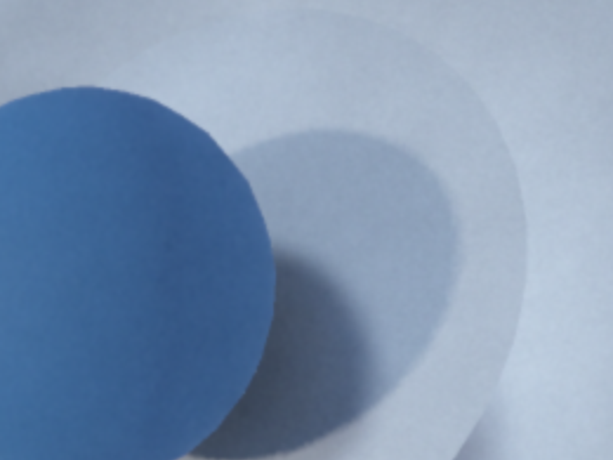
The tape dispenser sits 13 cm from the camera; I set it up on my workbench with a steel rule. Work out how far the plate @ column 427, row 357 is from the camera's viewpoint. Approximately 14 cm.
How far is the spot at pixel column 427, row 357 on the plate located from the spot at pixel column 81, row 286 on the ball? Close to 7 cm.
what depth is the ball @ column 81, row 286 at I'd estimate 9 cm.
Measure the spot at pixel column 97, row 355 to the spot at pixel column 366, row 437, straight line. Looks like 6 cm.
